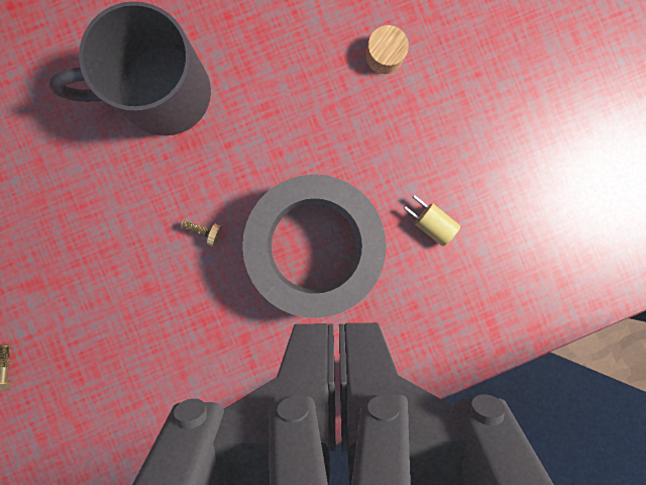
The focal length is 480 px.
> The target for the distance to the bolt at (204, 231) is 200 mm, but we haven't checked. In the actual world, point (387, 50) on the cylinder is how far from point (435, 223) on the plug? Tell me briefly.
Estimated: 156 mm.
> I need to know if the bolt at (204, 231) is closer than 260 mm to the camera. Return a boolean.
False
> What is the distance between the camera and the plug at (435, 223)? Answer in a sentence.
The camera is 410 mm from the plug at (435, 223).
